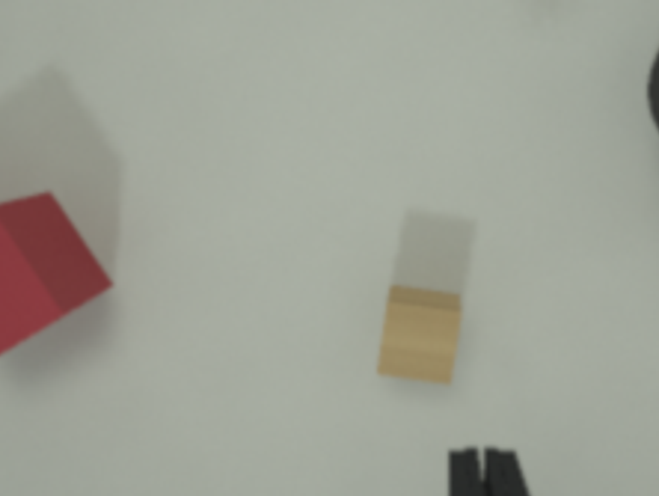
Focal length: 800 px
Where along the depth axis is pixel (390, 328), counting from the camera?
Approx. 20.4 centimeters.

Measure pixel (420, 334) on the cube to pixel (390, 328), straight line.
Approx. 0.8 centimeters.

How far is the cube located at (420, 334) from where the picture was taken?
Approx. 20.3 centimeters.

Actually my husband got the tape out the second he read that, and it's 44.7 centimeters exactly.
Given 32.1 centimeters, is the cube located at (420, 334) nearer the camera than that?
No.

